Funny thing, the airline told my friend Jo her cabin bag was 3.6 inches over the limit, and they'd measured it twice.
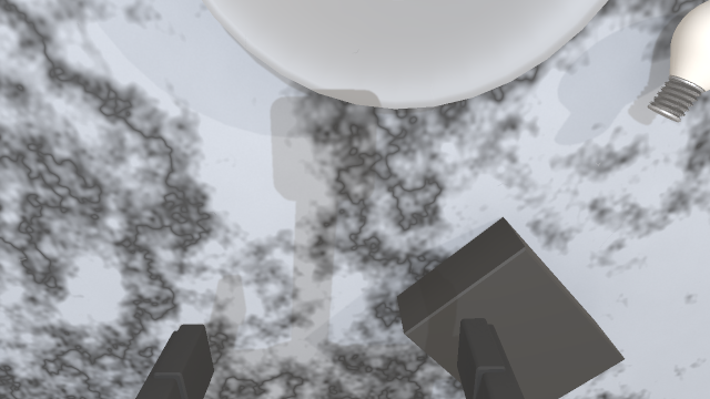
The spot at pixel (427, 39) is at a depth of 5.7 inches.
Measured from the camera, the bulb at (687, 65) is 5.7 inches away.
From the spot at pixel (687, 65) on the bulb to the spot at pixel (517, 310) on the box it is 4 inches.
